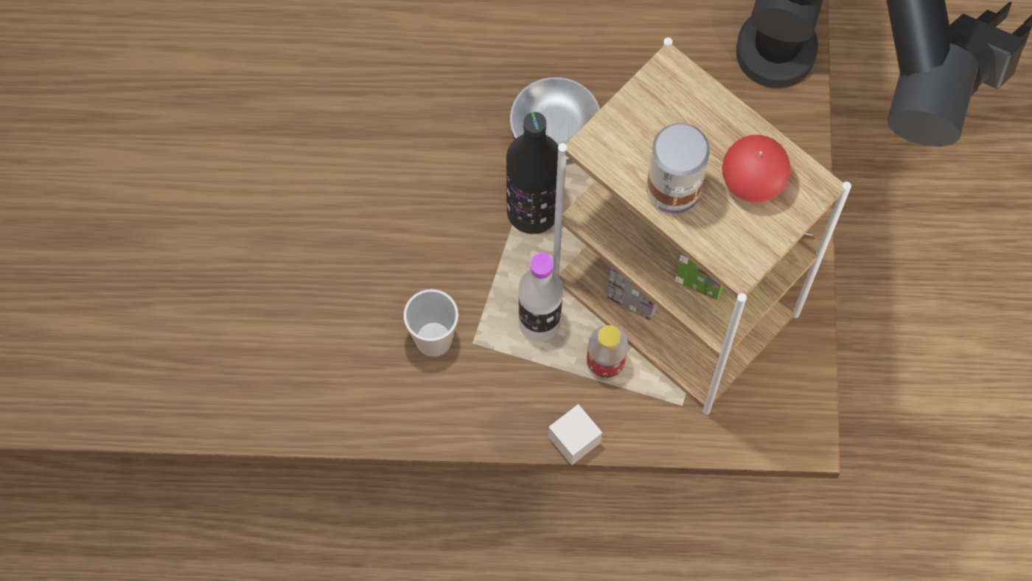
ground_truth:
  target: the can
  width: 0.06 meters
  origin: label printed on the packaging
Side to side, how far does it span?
0.06 meters

